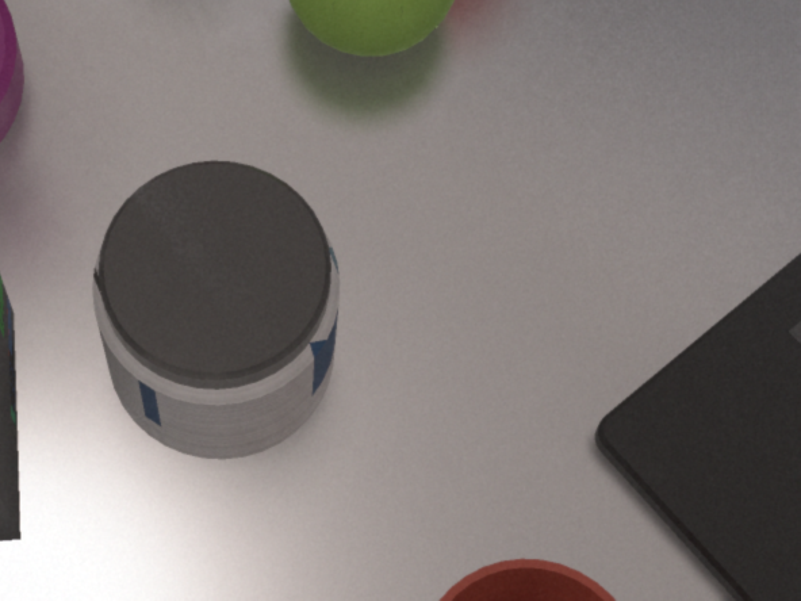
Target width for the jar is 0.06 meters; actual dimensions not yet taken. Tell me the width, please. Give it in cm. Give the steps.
Distance from the camera ≈ 74.9 cm
Opposite edges: (95, 309), (337, 309)
Size in the image = 337 - 95 = 242 px
Focal length ≈ 2170 px
Real size = distance from the camera * size in the image / focal length = 74.9 * 242 / 2170 = 8.4 cm
